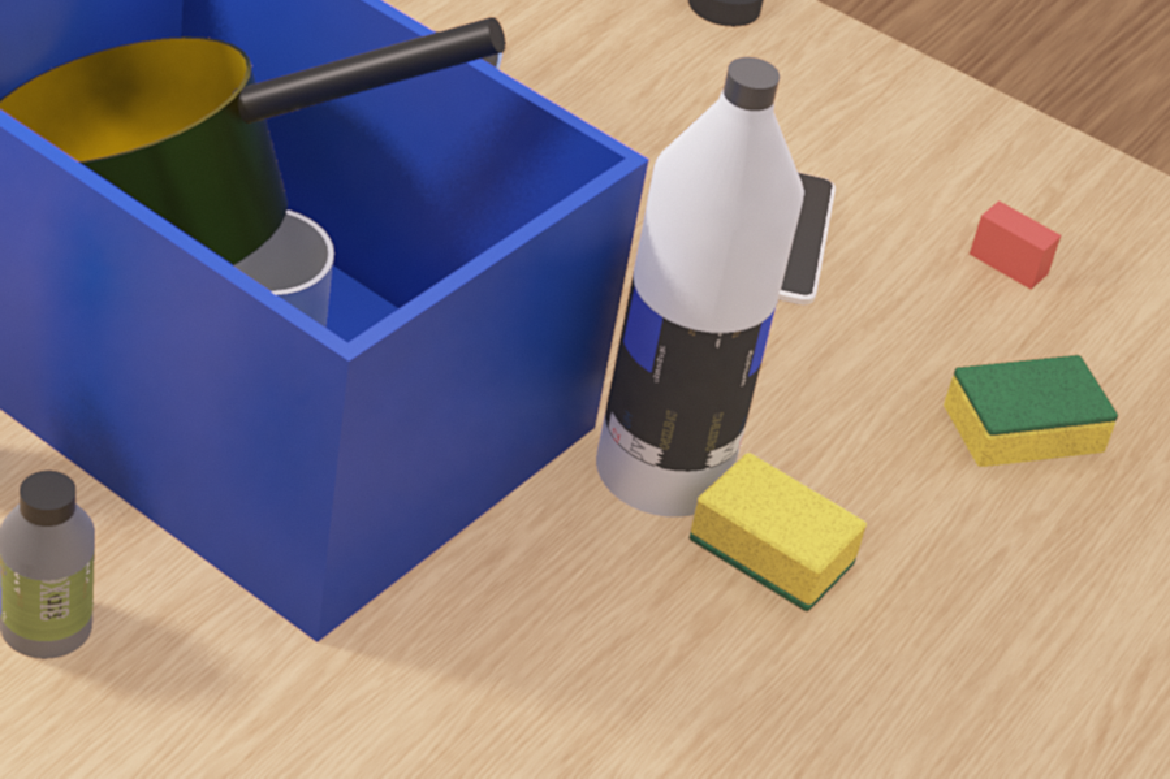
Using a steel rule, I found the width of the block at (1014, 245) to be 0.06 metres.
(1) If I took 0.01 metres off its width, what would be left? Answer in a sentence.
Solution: It works out to 0.05 metres.
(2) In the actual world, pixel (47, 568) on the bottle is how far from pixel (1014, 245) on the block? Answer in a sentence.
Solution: The vector from pixel (47, 568) on the bottle to pixel (1014, 245) on the block has a length of 0.76 metres.
